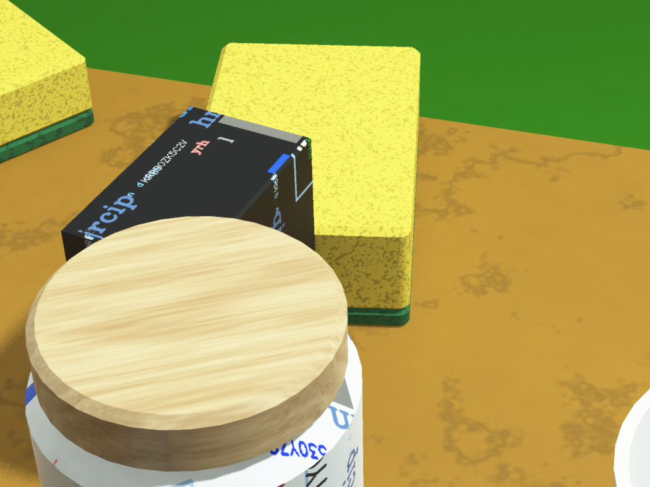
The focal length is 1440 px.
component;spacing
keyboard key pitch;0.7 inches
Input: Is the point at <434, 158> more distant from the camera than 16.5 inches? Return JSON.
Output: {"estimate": true}
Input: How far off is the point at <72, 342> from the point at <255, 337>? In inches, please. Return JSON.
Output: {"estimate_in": 1.4}
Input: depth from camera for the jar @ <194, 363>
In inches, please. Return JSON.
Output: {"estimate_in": 10.8}
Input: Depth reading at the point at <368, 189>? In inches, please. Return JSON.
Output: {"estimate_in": 17.3}
